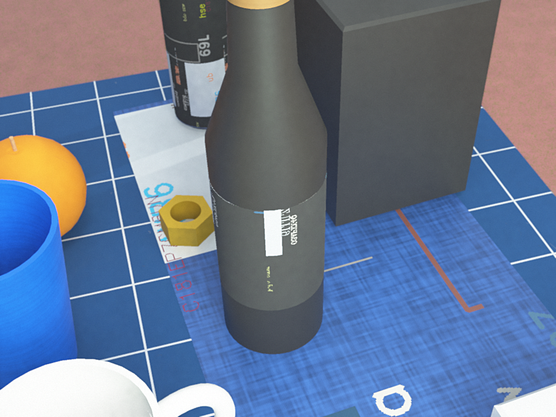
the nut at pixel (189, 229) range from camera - 0.51 metres
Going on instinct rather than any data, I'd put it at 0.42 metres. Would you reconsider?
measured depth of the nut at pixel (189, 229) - 0.51 metres
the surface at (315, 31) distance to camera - 0.46 metres
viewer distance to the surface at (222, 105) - 0.36 metres
